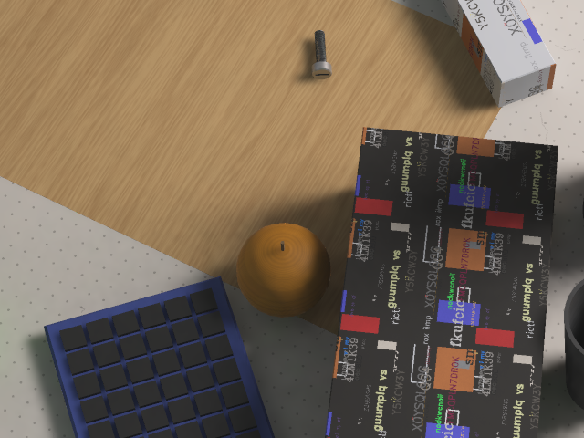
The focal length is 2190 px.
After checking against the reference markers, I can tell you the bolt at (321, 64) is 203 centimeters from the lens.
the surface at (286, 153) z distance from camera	201 centimeters
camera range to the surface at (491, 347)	179 centimeters
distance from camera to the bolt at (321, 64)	203 centimeters
